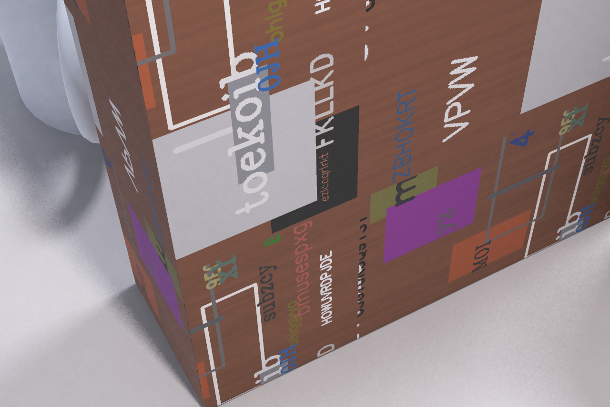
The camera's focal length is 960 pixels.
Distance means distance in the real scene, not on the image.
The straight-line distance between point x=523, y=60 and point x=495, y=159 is 3 cm.
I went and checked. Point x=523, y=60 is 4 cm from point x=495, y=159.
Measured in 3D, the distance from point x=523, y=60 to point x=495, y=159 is 4 cm.
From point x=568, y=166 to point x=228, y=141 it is 15 cm.
